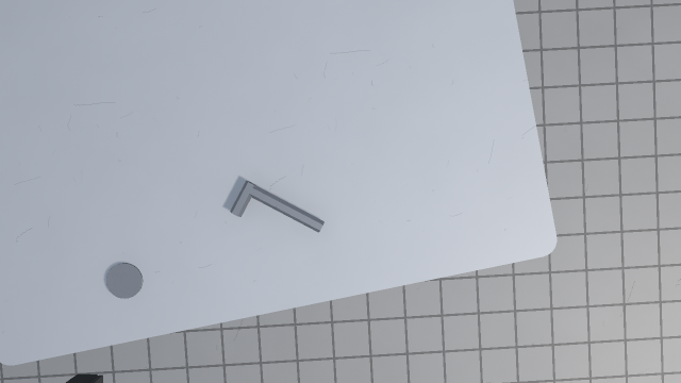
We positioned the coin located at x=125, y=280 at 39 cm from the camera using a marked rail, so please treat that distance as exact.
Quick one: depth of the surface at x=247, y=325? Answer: Roughly 39.5 cm
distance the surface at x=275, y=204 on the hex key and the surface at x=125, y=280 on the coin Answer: Roughly 11.5 cm
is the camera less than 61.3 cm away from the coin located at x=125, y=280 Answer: Yes
